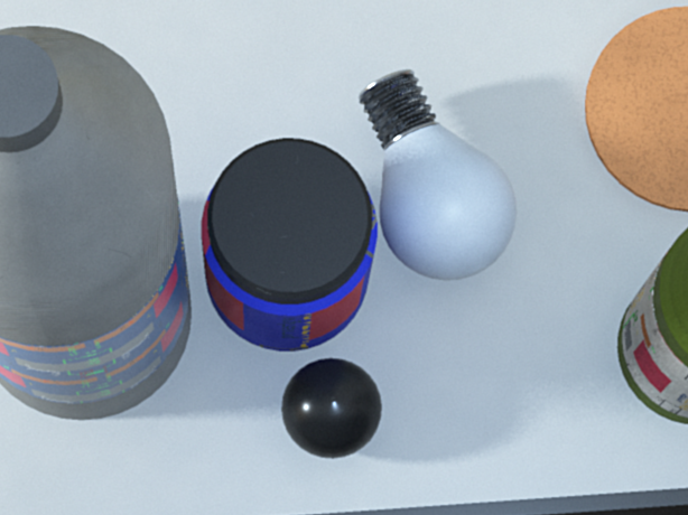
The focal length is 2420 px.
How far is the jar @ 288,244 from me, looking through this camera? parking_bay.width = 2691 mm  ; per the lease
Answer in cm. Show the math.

Real span ~ 6.5 cm
Edge pixels: (202, 244), (375, 244)
Apparent span = 375 - 202 = 173 px
Depth = focal length * real span / apparent span = 2420 * 6.5 / 173 = 90.9 cm
